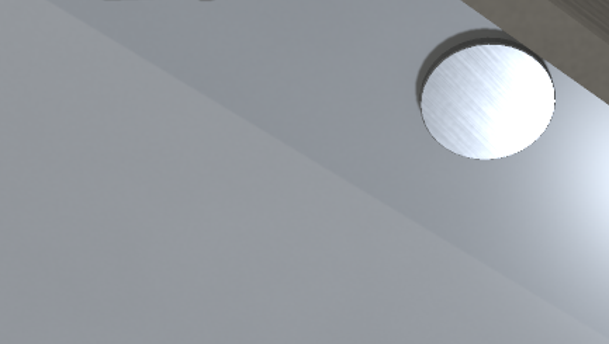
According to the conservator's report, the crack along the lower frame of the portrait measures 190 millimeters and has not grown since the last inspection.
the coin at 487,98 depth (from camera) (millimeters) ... 129
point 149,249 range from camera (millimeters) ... 153
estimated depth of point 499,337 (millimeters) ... 158
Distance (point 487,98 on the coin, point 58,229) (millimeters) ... 72
